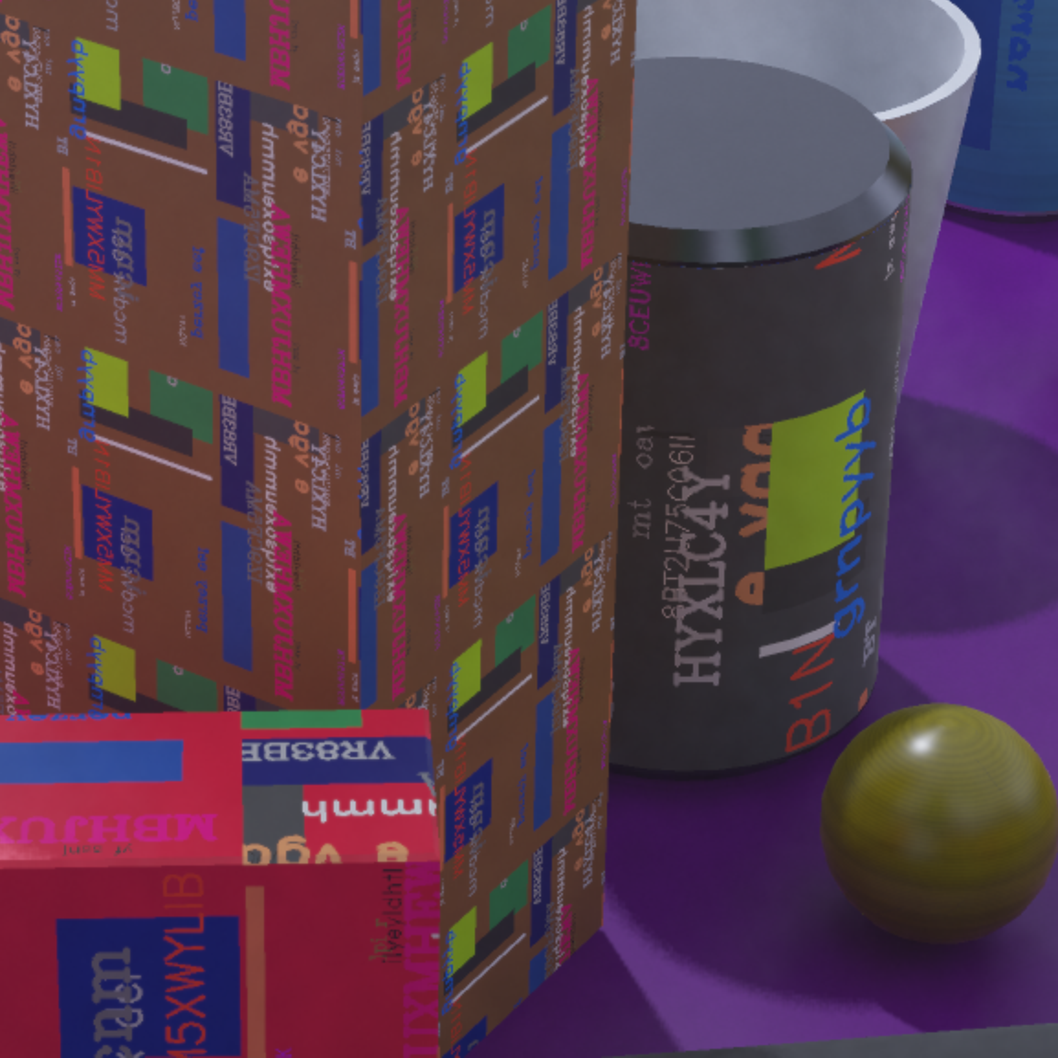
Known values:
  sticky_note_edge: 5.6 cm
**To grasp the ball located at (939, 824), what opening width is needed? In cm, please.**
about 3.9 centimeters

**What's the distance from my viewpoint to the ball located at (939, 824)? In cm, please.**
about 71.6 centimeters

